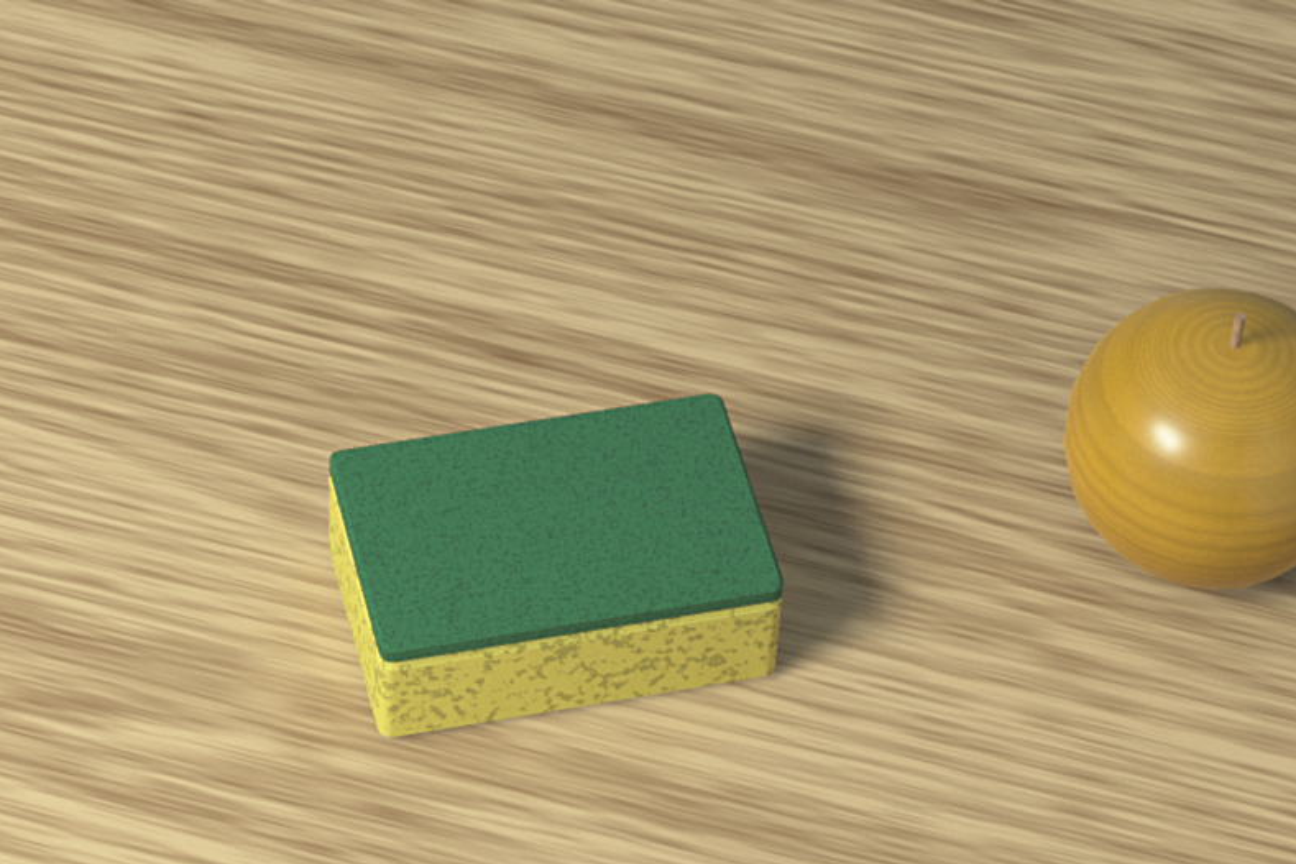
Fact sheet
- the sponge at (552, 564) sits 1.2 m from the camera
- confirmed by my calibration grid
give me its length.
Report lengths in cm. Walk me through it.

Distance from the camera = 120.0 cm (as stated)
Edges: (342, 597), (763, 528)
Apparent span = sqrt((763 - 342)**2 + (597 - 528)**2) = 427 px
Focal length ~ 5380 px
Real span = distance from the camera * apparent span / focal length = 120.0 * 427 / 5380 = 9.5 cm
